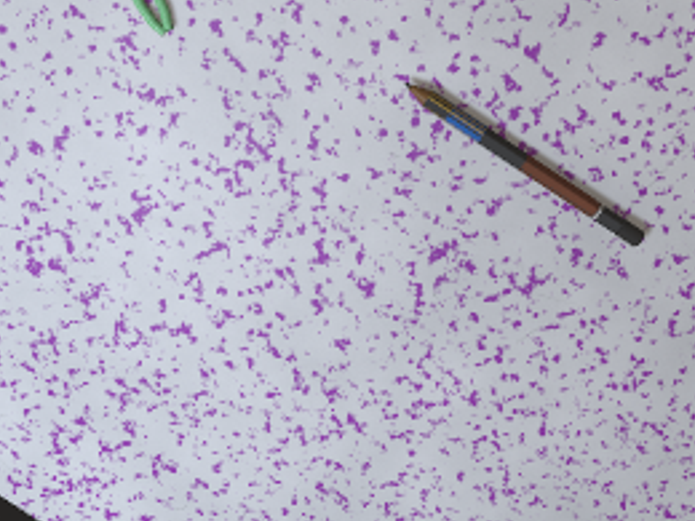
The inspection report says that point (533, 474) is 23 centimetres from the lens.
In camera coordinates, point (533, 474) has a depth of 23 centimetres.
